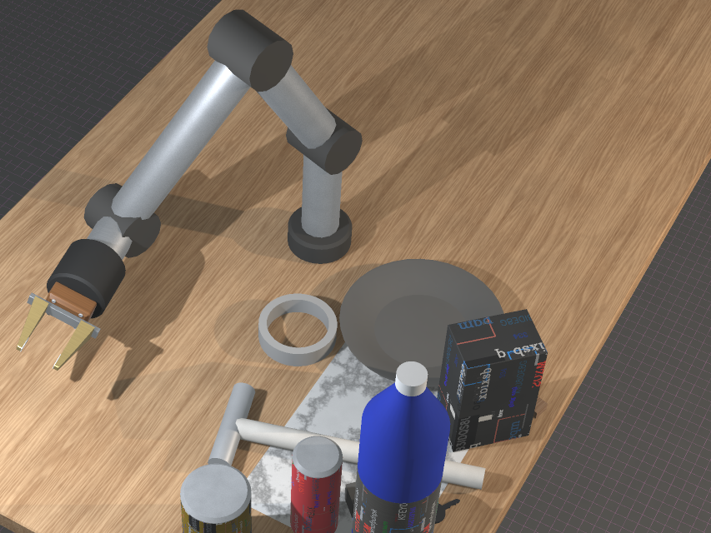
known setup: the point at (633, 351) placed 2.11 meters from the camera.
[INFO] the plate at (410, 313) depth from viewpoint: 1.37 meters
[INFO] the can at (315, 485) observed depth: 1.15 meters
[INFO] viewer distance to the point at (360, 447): 1.1 meters
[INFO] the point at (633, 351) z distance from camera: 2.11 meters
